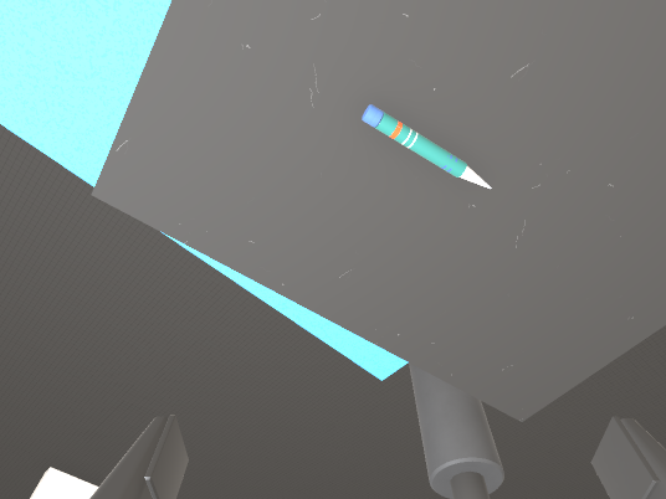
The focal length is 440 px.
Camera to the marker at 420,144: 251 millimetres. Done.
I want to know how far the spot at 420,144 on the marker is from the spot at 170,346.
1085 millimetres.
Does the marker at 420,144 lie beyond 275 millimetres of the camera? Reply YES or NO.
NO.
